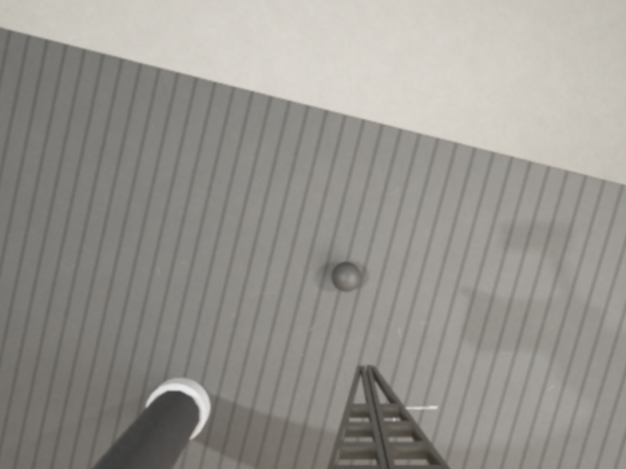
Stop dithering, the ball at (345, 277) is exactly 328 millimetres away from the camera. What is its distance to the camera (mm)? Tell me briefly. The answer is 328 millimetres.
